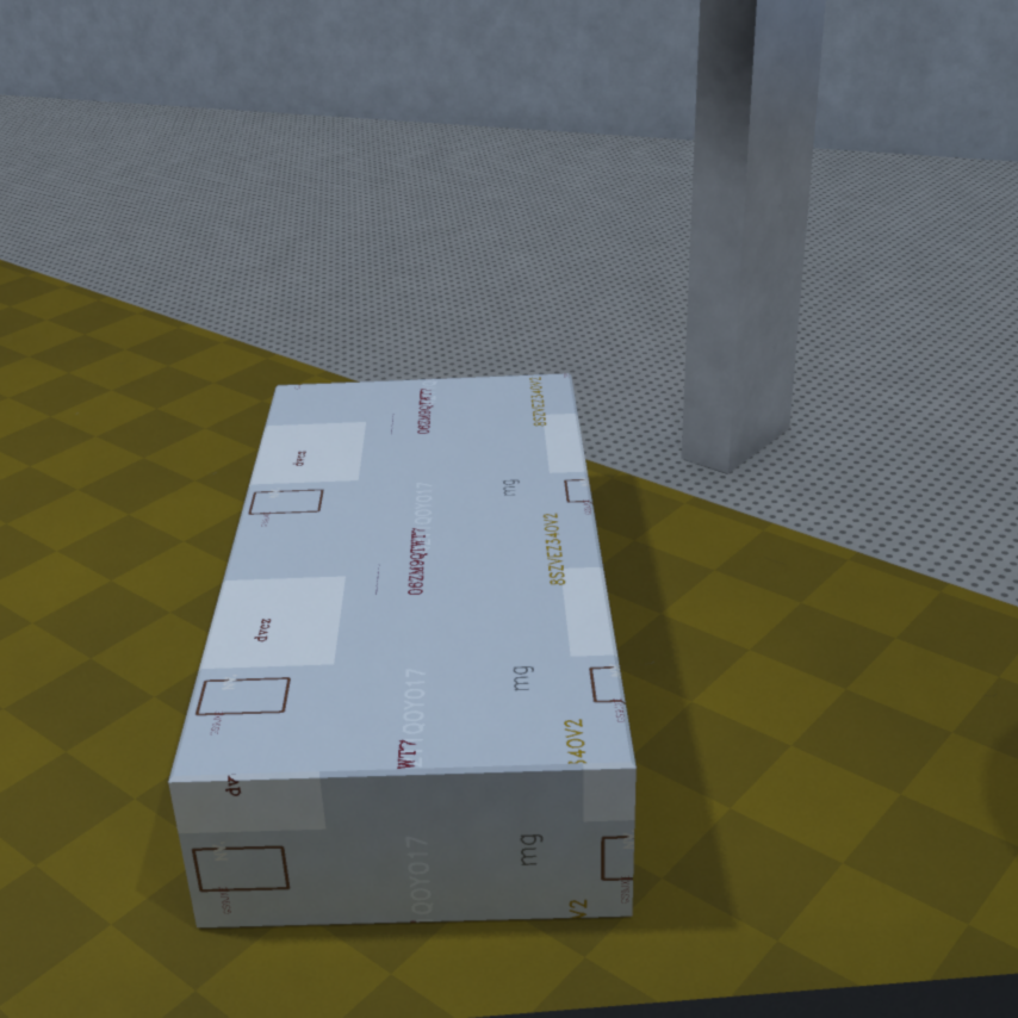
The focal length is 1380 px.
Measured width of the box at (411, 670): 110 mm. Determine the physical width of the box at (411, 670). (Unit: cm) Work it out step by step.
Physical size = 11.0 cm (your figure)
No estimate is needed, so the answer is 11.0 cm.
